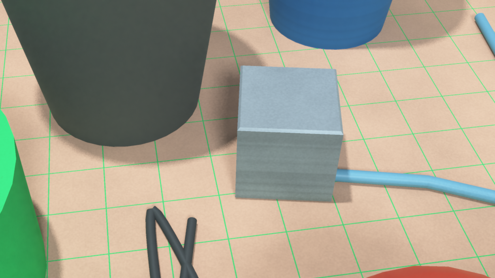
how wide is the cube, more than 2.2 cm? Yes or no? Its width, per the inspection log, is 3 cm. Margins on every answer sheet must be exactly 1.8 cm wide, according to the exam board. yes
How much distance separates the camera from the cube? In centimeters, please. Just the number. 19.6
